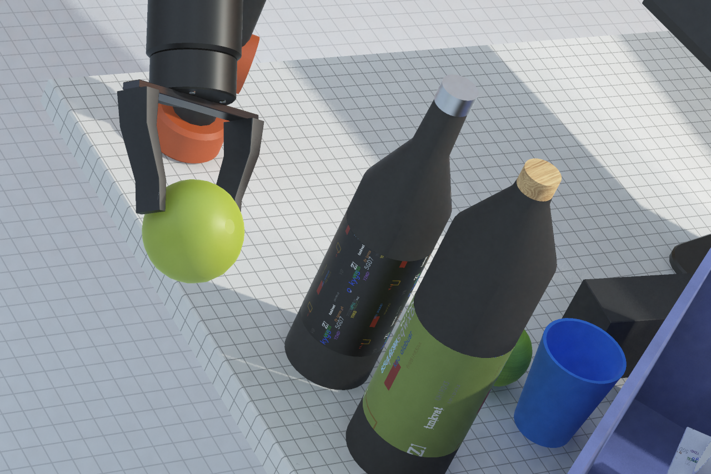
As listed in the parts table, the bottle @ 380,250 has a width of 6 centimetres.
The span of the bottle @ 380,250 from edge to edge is 6 centimetres.
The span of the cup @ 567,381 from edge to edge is 5 centimetres.
